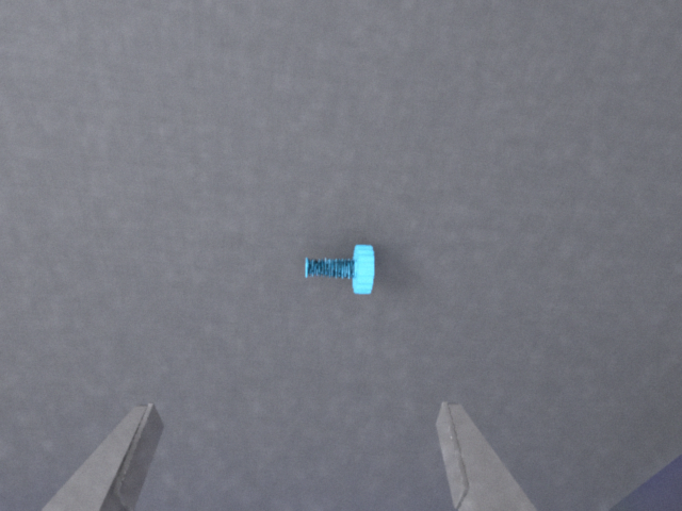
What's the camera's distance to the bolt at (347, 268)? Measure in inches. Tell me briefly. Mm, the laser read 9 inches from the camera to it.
Based on your figure, 9 inches.
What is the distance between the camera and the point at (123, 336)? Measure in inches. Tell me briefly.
11 inches from the camera.
